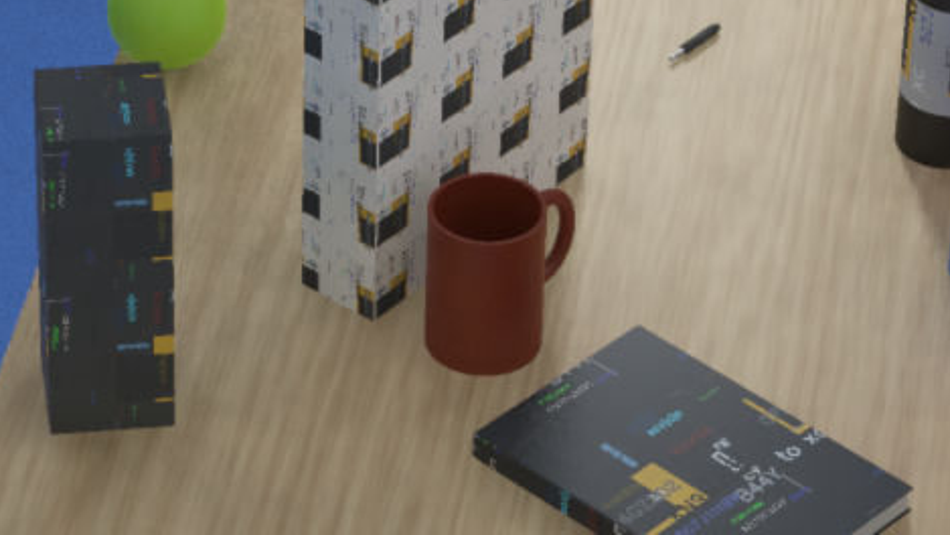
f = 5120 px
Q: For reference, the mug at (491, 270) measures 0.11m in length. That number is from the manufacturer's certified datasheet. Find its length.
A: 0.11m
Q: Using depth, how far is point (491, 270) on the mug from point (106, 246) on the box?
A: Around 0.22m
